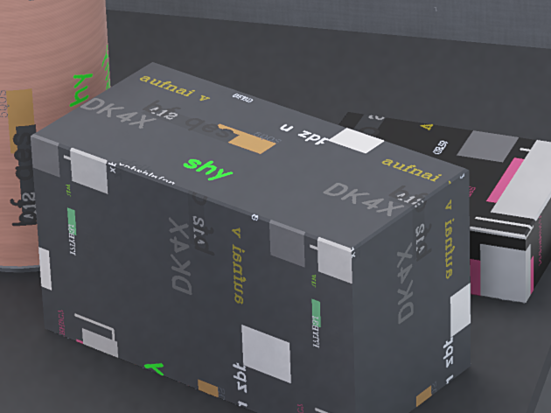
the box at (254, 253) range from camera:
1.23m
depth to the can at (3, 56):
1.3m
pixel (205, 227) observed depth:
1.24m
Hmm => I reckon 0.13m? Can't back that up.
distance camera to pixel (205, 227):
1.24m
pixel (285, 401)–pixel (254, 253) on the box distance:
0.05m
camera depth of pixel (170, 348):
1.28m
